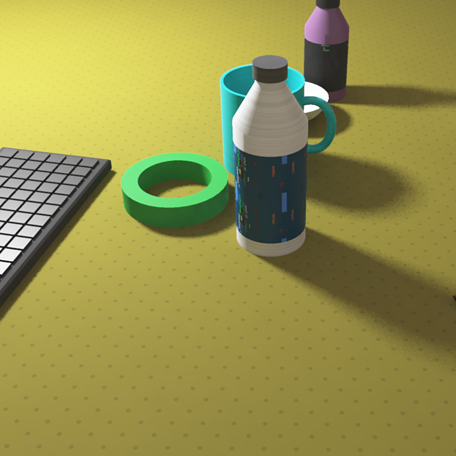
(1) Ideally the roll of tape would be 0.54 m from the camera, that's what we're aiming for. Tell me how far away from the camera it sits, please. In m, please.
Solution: I'd say 0.74 m.
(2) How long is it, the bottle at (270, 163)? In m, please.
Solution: Somewhere around 0.19 m.
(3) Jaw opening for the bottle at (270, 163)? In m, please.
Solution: Around 0.06 m across.
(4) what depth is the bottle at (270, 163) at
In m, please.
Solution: Estimated at 0.66 m.
